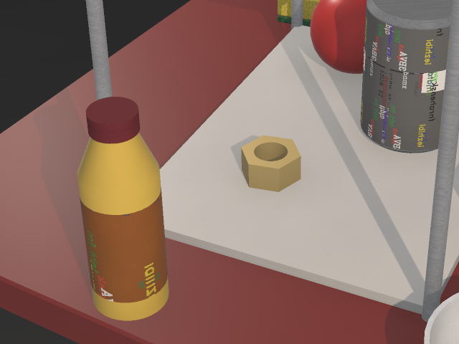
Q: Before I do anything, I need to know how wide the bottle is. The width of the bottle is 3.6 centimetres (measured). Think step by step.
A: Physical size ≈ 3.6 cm (your figure)
Answer: 3.6 cm
